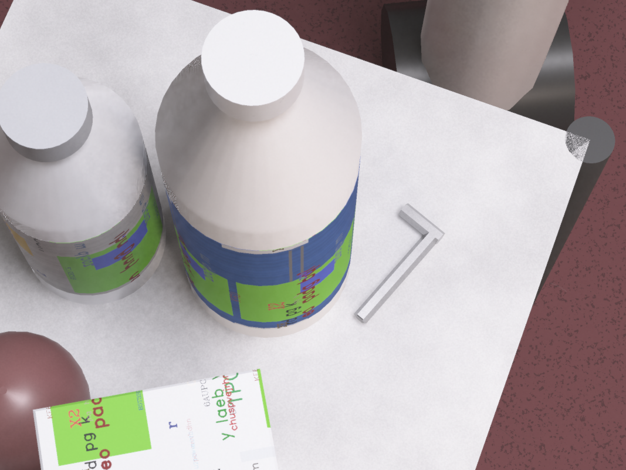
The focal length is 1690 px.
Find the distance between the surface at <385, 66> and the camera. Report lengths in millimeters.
around 1126 mm
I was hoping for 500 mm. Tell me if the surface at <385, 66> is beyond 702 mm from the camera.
yes
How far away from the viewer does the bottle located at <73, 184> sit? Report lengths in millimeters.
around 574 mm
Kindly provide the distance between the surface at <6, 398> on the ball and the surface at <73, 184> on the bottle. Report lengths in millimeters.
around 93 mm
